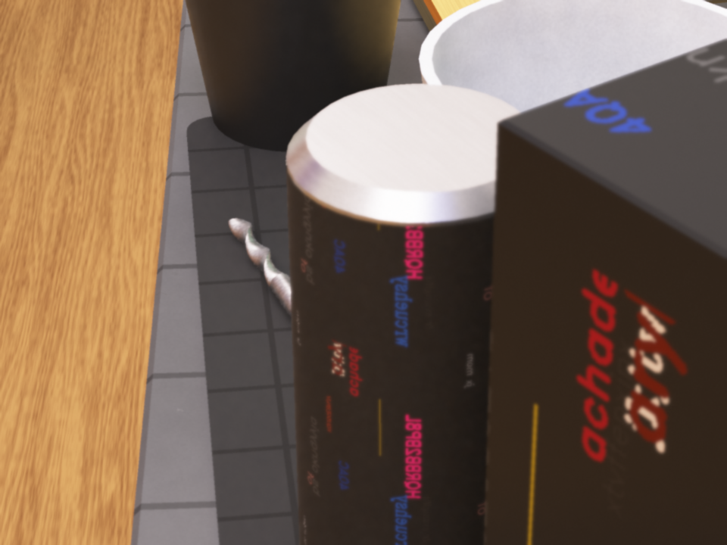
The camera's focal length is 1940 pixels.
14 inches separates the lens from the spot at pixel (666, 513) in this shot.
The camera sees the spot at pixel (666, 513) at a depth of 14 inches.
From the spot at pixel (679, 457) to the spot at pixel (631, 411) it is 0.5 inches.
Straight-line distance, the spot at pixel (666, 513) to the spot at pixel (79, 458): 78.4 inches.
